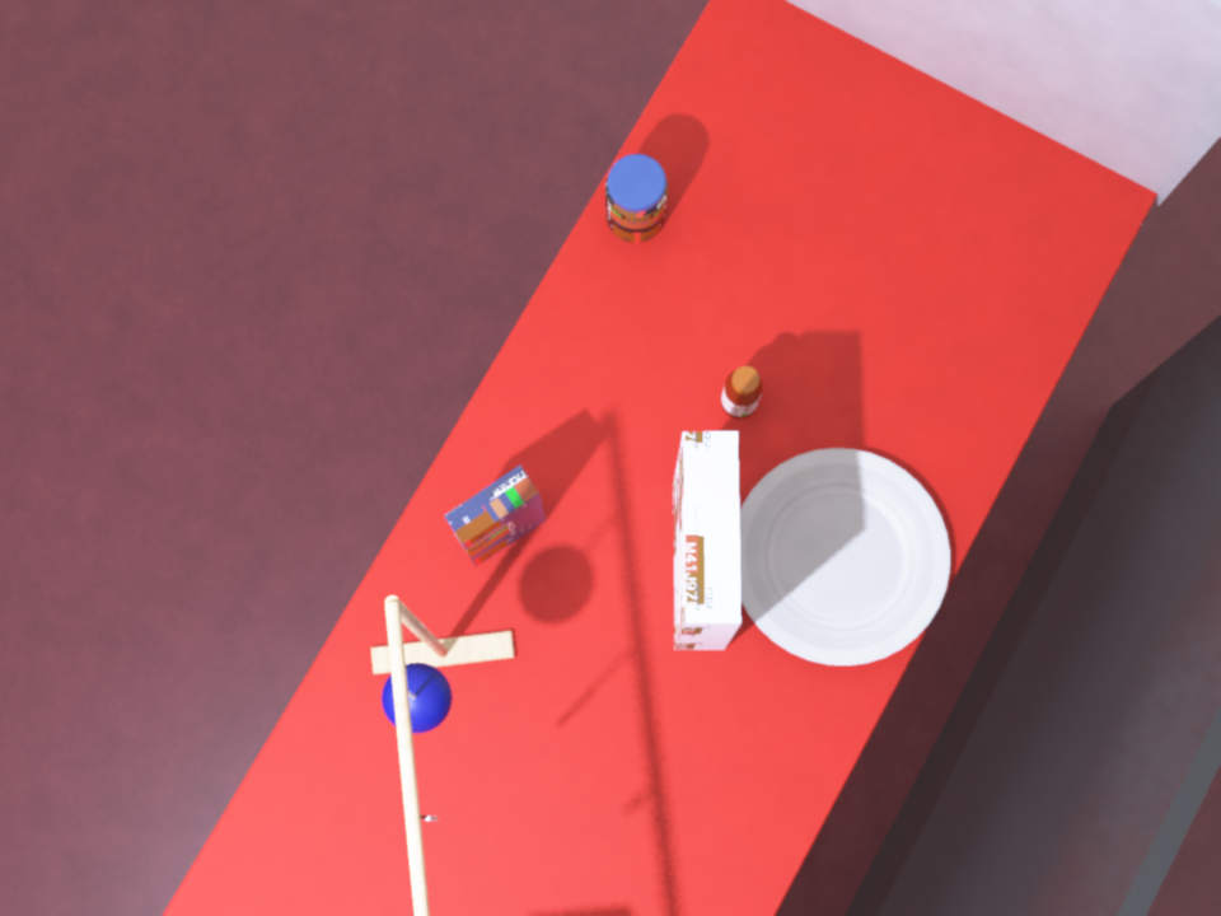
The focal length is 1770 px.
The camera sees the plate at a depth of 2.03 m.
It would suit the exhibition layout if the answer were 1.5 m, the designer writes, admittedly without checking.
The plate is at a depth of 2.03 m.
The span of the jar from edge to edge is 0.07 m.
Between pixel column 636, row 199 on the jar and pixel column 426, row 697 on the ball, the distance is 0.66 m.
